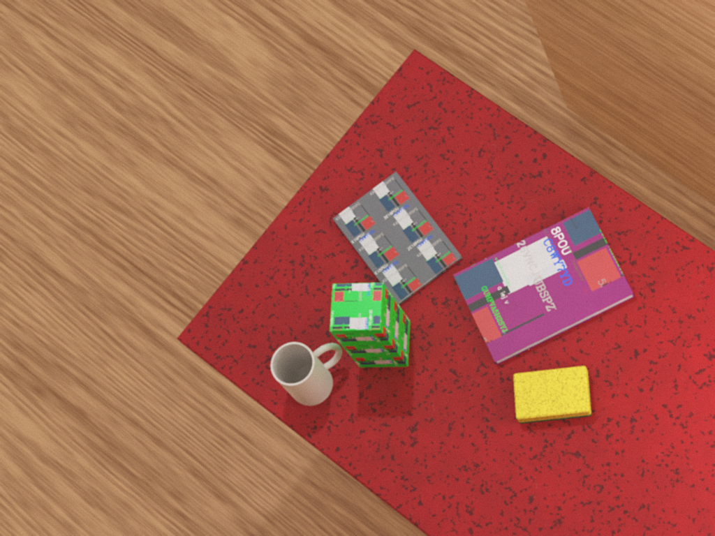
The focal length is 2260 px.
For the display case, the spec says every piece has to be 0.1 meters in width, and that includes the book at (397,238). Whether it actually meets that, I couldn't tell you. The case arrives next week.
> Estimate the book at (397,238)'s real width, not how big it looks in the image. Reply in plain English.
About 0.12 meters across.
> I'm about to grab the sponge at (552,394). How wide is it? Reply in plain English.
It measures about 0.07 meters.
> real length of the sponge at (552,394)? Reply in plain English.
0.11 meters.
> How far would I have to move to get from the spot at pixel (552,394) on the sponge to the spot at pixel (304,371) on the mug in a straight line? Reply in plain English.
Around 0.39 meters, point to point.
